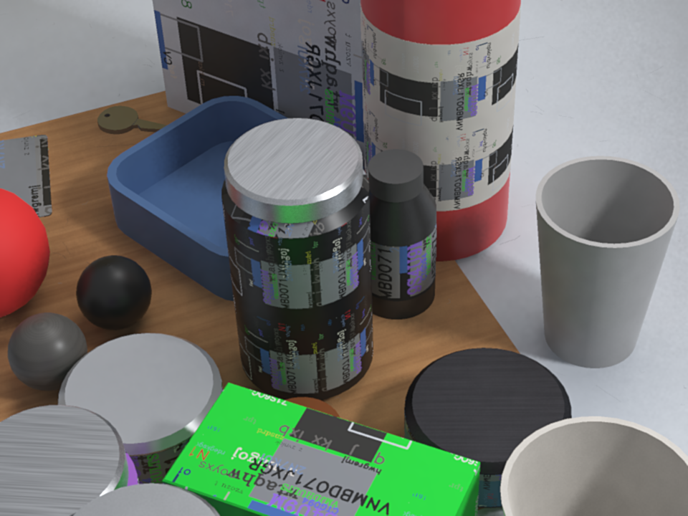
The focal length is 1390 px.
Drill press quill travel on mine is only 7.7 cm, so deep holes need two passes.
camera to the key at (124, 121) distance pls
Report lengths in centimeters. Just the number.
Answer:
94.3
